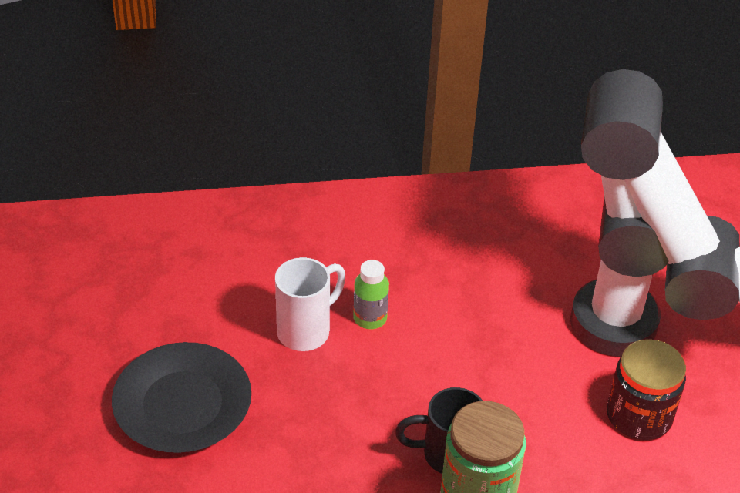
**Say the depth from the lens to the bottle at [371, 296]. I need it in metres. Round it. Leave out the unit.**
1.7

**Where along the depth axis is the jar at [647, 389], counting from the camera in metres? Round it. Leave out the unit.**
1.6

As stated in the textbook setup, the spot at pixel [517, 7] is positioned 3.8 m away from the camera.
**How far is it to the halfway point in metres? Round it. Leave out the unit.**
1.9

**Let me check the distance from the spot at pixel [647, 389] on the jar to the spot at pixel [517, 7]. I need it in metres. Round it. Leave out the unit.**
2.4

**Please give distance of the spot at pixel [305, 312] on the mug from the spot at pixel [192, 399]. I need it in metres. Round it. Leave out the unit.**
0.2

